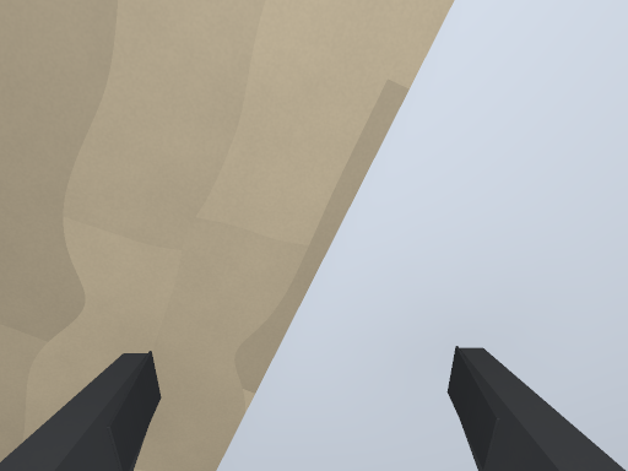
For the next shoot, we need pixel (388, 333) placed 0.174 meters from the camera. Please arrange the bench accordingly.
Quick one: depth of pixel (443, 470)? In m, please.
~0.139 meters
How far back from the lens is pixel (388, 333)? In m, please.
~0.114 meters
